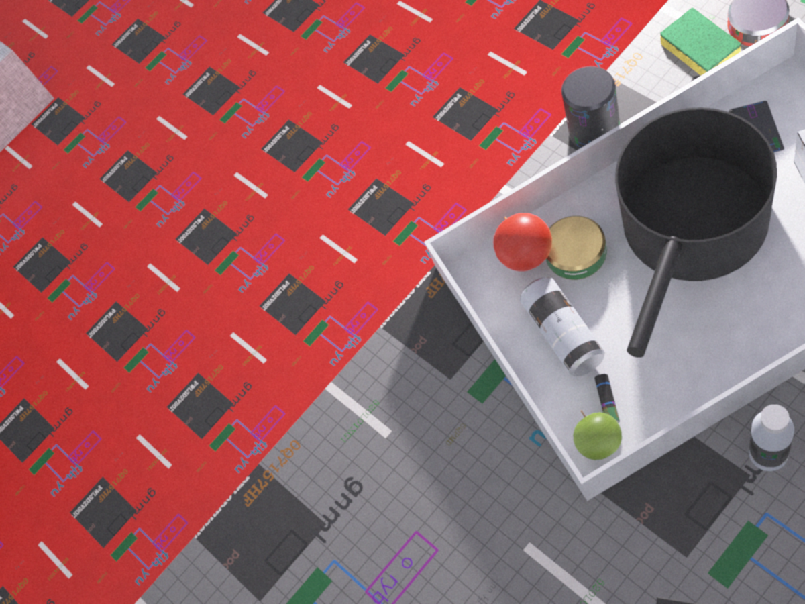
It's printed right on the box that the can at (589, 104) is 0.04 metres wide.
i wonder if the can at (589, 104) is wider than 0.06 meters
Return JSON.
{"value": false}
